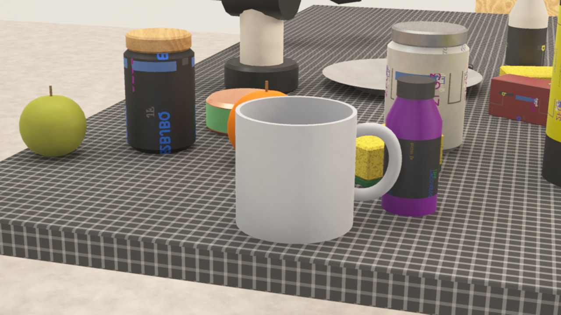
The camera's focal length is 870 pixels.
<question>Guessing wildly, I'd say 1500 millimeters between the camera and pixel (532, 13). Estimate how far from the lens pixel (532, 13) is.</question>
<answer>Somewhere near 1102 millimeters.</answer>
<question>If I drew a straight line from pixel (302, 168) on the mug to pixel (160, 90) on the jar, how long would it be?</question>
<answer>Around 250 millimeters, point to point.</answer>
